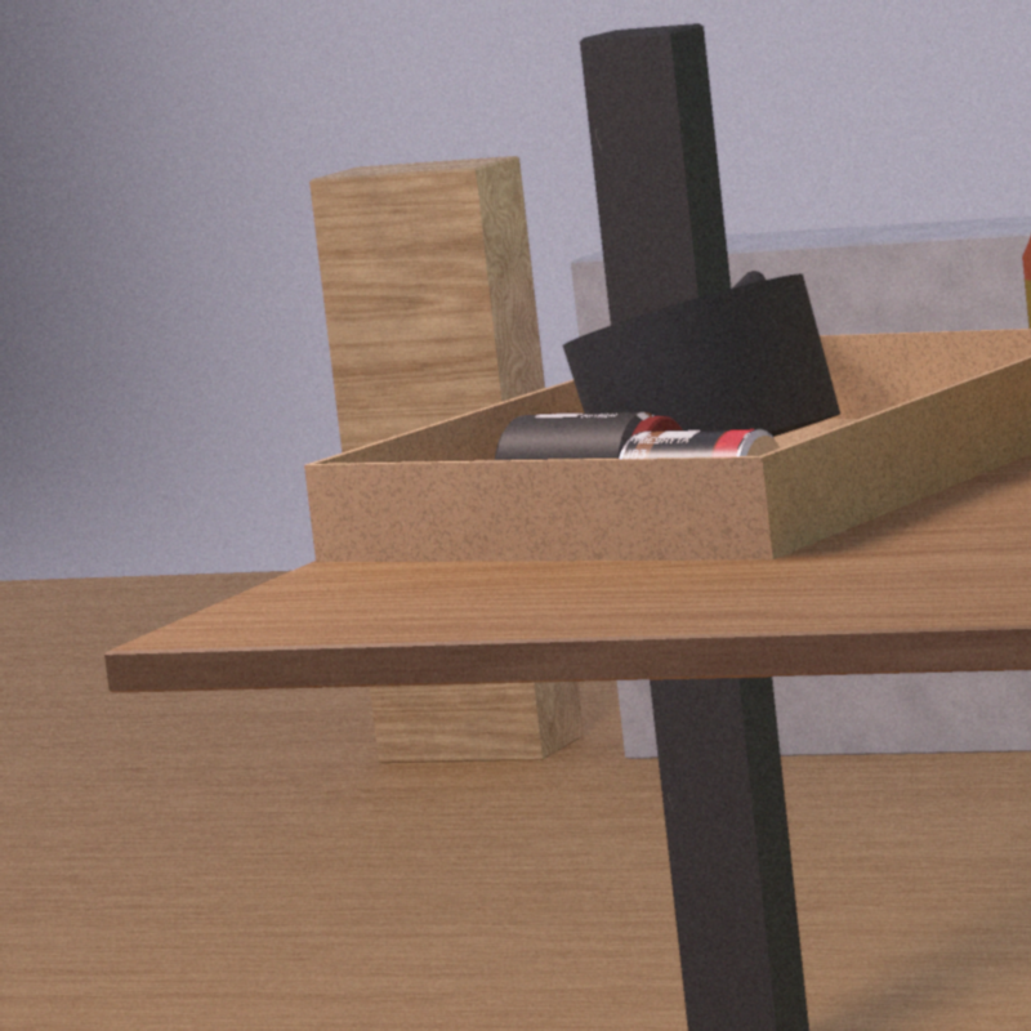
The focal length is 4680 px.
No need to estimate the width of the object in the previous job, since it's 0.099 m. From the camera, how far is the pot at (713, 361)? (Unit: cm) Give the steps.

Actual size ≈ 10.4 cm
Edge pixels: (680, 302), (722, 430)
Size in the image = √((722 - 680)² + (430 - 302)²) = 135 px
Distance = focal length × actual size / size in the image = 4680 × 10.4 / 135 = 360.5 cm
